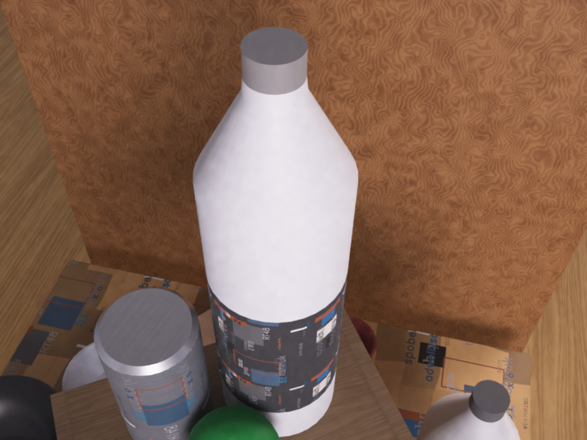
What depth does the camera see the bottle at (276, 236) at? Around 12.8 inches.
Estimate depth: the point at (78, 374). Around 34.2 inches.
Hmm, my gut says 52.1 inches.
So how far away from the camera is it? Around 34.2 inches.
